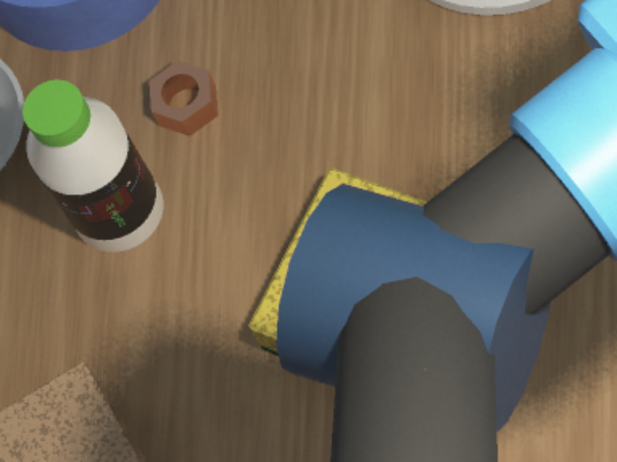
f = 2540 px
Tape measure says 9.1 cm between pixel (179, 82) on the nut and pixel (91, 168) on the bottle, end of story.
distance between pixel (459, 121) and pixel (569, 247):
30.1 cm
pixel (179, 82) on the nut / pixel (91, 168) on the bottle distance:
9.1 cm
